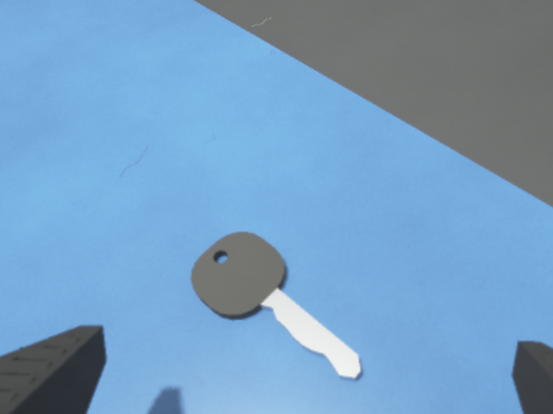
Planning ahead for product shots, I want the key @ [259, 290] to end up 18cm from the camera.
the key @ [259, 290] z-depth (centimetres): 15
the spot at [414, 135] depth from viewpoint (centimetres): 18
